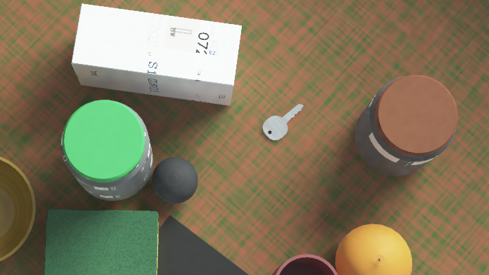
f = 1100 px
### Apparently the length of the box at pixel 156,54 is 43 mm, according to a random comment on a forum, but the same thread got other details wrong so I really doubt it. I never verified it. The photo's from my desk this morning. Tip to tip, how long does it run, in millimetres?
Around 161 mm long.

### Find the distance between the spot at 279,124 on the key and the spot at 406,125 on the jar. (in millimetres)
Around 167 mm.

